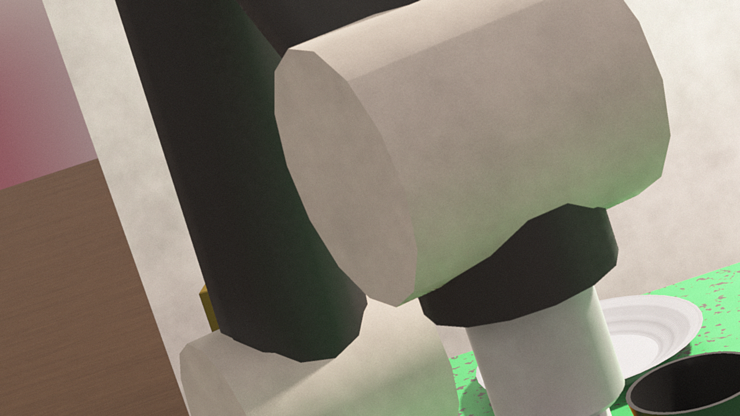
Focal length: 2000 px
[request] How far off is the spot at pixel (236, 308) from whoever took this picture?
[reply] ~41.9 inches.
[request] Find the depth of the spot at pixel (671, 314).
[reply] ~62.1 inches.
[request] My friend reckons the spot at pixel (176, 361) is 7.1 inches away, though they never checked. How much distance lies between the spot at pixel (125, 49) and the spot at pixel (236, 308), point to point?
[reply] ~34.4 inches.
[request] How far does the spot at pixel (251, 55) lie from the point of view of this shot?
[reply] ~39.9 inches.
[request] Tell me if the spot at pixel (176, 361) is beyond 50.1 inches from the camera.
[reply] Yes.
